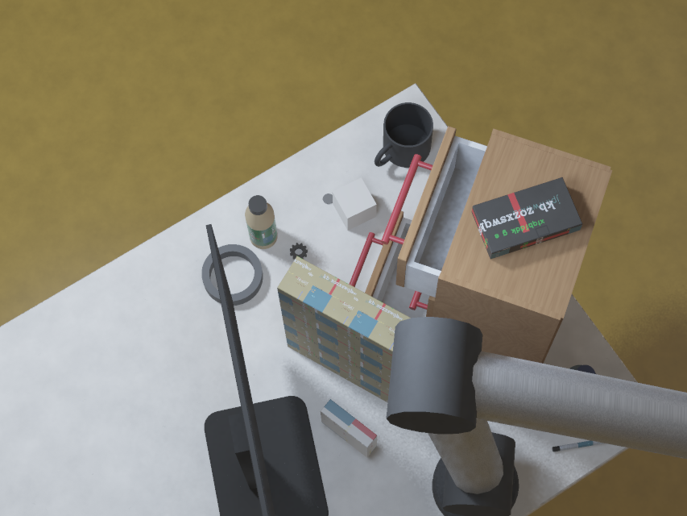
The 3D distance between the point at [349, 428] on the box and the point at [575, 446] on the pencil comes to 0.37 metres.
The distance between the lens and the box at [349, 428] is 2.14 metres.
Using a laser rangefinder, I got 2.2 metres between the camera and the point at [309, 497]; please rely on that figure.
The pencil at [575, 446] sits 2.23 metres from the camera.
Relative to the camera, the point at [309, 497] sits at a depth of 2.2 metres.
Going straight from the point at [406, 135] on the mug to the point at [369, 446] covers 0.59 metres.
